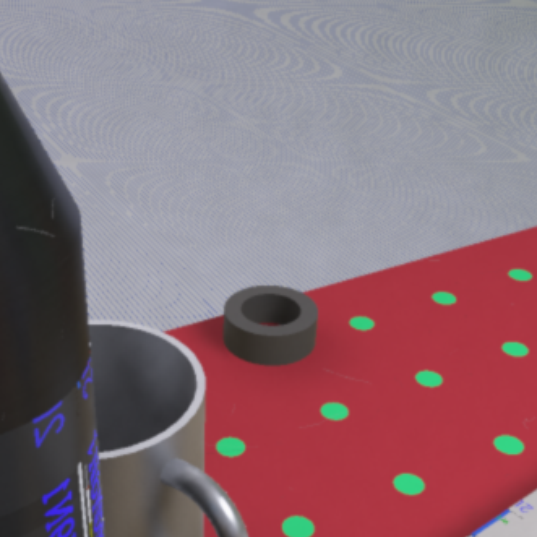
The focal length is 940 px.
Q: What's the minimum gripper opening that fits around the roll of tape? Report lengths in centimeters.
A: Approx. 4.7cm
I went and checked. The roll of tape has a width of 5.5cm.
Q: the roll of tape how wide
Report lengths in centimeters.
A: 5.5cm
